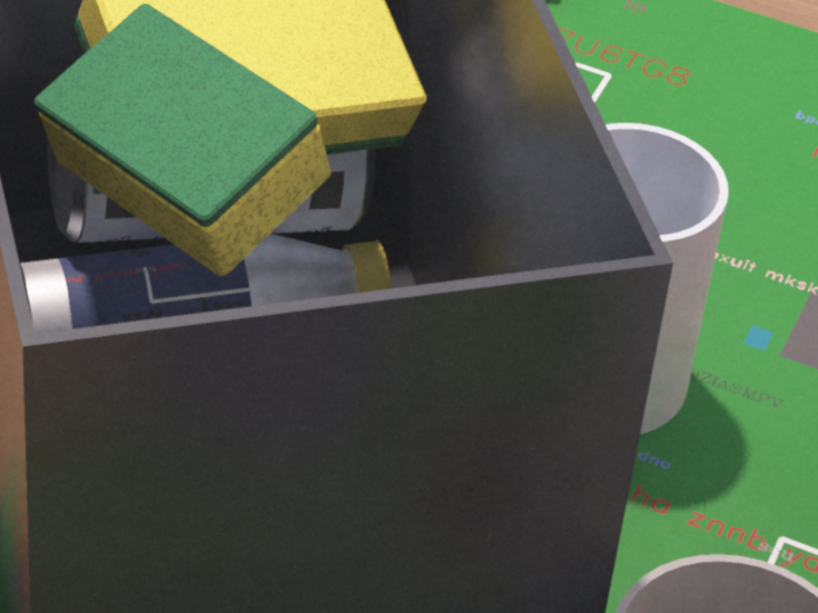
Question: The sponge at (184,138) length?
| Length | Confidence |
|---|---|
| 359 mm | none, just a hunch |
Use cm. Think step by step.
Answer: Distance from the camera ≈ 91.5 cm
Opposite edges: (78, 59), (292, 211)
Span in pixels = sqrt((292 - 78)^2 + (211 - 59)^2) = 262 px
Focal length ≈ 2670 px
True span = distance from the camera * span in pixels / focal length = 91.5 * 262 / 2670 = 9.0 cm
